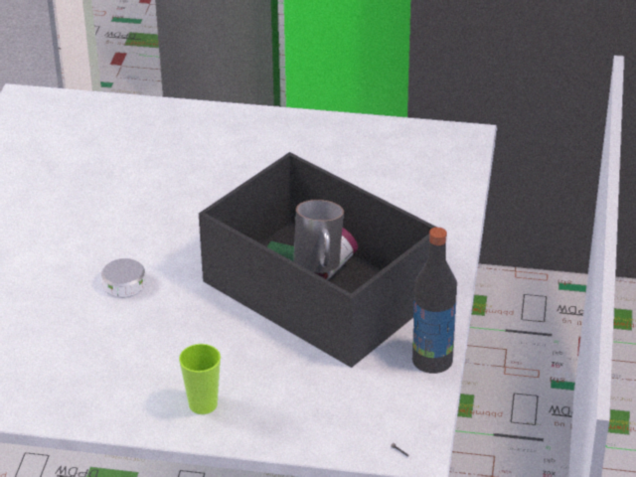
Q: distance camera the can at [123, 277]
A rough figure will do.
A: 329 centimetres
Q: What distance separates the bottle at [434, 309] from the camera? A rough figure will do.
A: 302 centimetres
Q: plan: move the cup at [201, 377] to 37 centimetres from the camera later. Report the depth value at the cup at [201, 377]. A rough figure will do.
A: 297 centimetres
